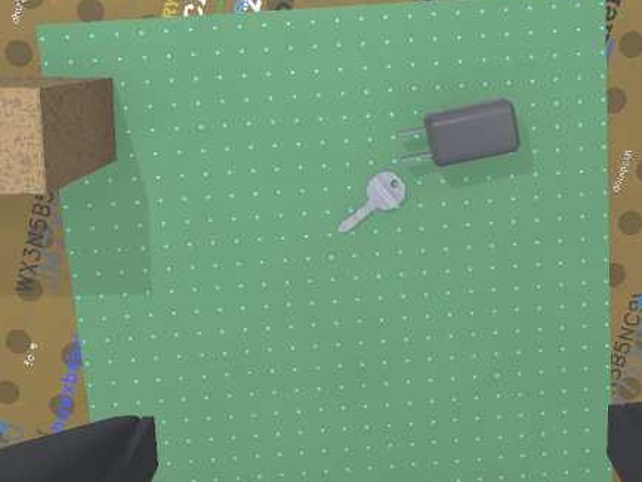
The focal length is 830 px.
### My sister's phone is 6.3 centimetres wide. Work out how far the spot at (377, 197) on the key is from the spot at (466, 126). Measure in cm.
About 6.1 centimetres

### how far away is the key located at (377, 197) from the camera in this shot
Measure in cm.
About 42.1 centimetres

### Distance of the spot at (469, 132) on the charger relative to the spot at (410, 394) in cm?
About 14.9 centimetres

